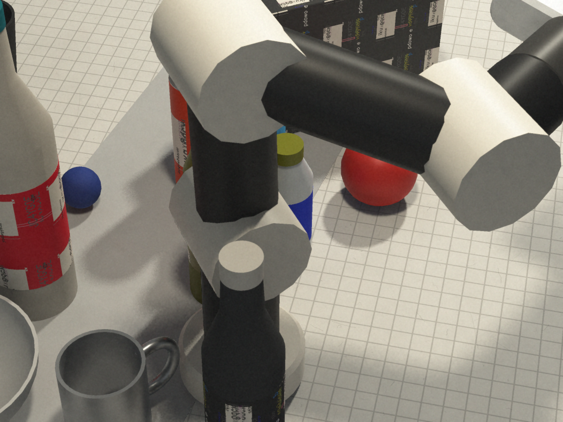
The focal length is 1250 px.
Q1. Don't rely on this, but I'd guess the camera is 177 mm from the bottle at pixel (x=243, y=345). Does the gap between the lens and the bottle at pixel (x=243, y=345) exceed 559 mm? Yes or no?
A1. yes

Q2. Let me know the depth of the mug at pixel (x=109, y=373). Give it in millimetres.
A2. Its depth is about 1006 mm.

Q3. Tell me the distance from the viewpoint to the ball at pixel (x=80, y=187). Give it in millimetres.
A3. About 1167 mm.

